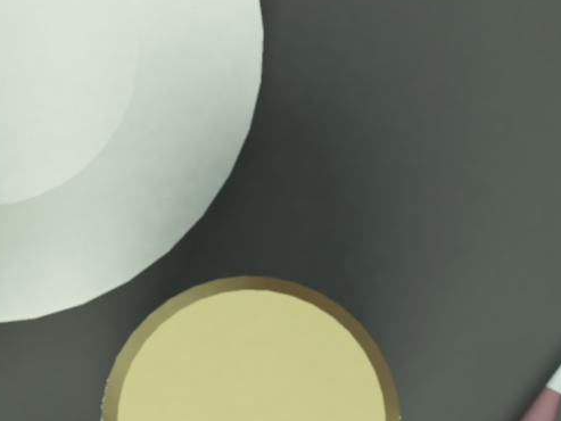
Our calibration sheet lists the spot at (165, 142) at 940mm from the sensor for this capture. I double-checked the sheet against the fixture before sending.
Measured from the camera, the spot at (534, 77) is 961mm away.
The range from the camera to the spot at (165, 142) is 940mm.
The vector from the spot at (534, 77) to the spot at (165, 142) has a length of 122mm.
